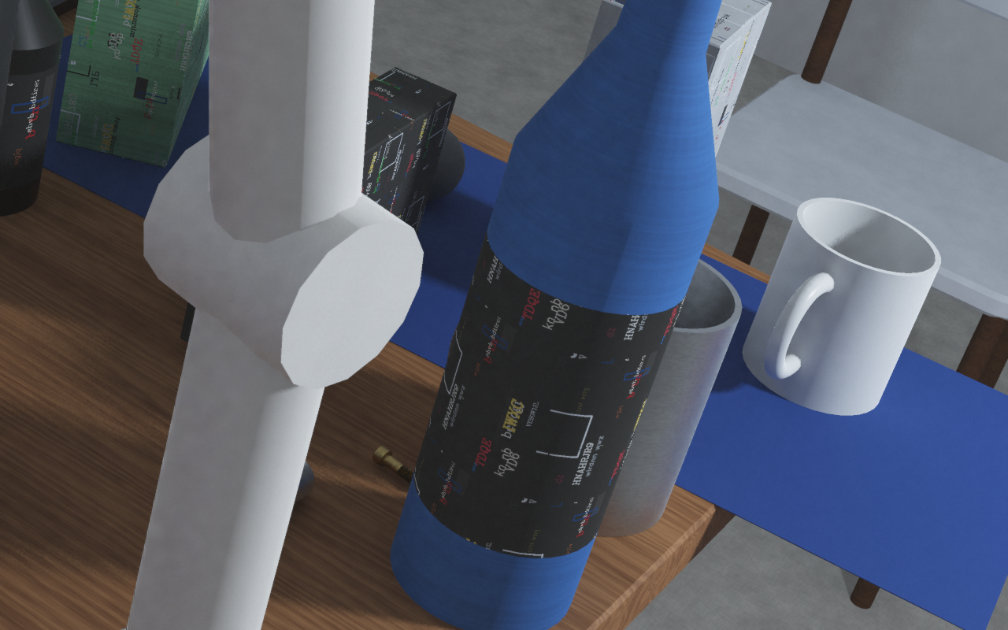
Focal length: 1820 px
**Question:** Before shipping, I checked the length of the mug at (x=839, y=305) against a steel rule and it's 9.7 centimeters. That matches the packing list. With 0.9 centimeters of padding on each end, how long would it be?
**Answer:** 11.5 centimeters

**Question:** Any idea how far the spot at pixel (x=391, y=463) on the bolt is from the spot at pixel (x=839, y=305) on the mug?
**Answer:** About 21.8 centimeters

